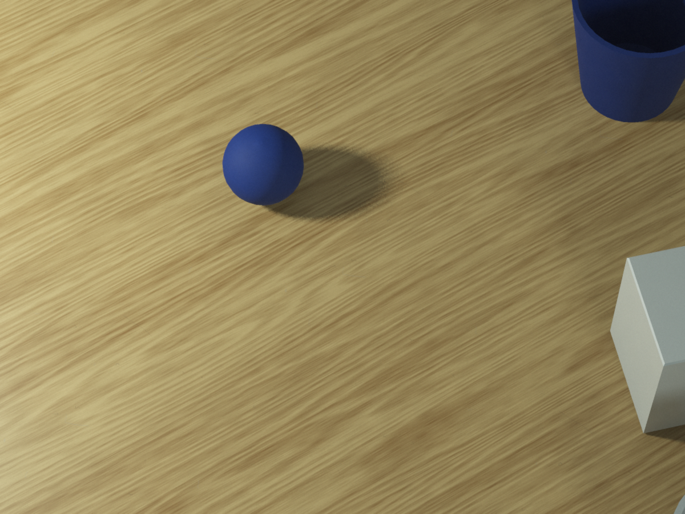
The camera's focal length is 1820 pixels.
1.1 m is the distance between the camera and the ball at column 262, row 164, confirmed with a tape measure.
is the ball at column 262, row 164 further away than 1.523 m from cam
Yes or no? no
